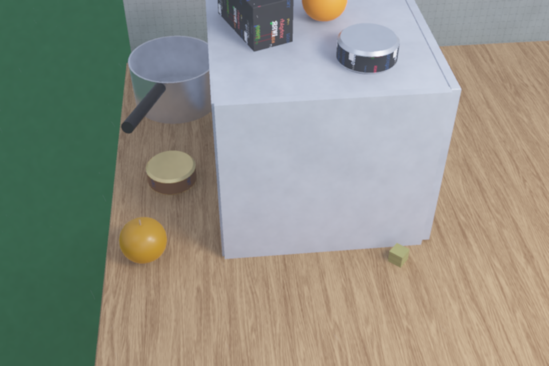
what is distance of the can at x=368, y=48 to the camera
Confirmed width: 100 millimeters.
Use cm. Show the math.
Physical size = 10.0 cm (given)
Endpoints: (337, 46), (398, 51)
Size in the image = √((398 - 337)² + (51 - 46)²) = 61 px
Focal length ≈ 700 px
Distance = focal length · physical size / size in the image = 700 · 10.0 / 61 = 114.8 cm
